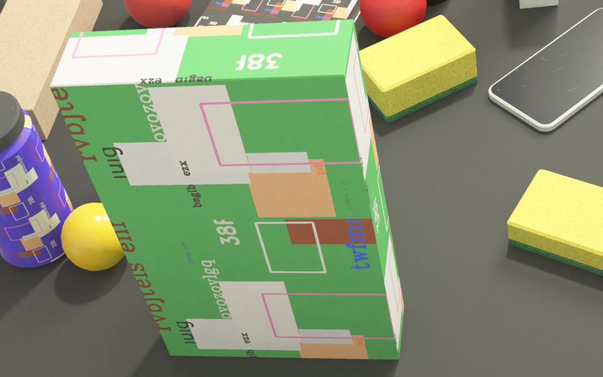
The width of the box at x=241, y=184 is 19 cm.
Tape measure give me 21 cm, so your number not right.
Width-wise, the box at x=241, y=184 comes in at 21 cm.
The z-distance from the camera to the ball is 103 cm.
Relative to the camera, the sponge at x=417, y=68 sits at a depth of 113 cm.
